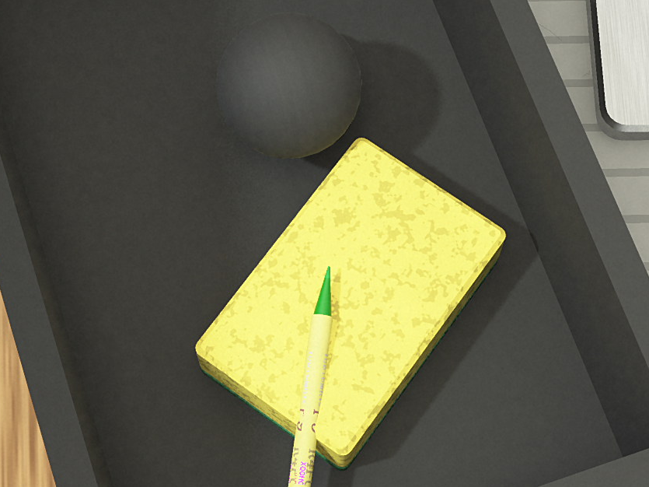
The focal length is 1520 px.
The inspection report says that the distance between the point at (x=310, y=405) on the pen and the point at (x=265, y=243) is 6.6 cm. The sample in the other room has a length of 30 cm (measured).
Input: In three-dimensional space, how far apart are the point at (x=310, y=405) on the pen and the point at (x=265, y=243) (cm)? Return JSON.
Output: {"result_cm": 6.6}
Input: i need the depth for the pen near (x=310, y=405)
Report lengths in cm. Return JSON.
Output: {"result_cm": 43.2}
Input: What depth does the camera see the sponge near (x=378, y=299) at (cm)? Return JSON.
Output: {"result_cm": 44.5}
